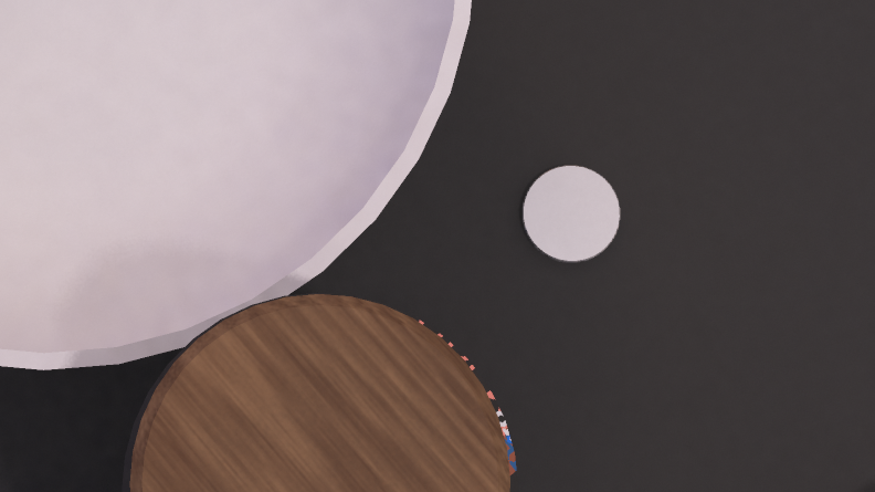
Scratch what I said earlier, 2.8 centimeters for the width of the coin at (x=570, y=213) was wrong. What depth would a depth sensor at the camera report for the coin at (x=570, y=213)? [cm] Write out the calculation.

Actual size ≈ 1.9 cm
Edges: (536, 179), (605, 248)
Size in pixels = √((605 - 536)² + (248 - 179)²) = 98 px
Focal length ≈ 2650 px
Distance from the camera = focal length × actual size / size in pixels = 2650 × 1.9 / 98 = 51.4 cm
